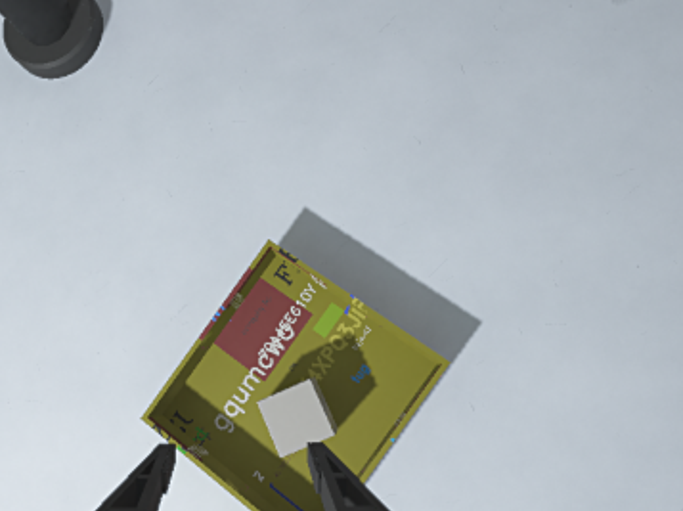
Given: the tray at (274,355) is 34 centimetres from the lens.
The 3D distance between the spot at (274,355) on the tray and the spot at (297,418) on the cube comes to 5 centimetres.
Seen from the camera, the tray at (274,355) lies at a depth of 34 centimetres.
